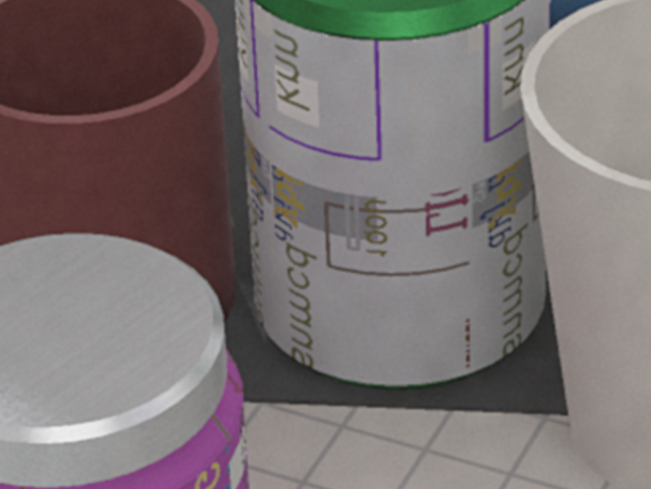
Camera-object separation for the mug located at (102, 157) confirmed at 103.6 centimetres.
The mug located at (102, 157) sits 103.6 centimetres from the camera.
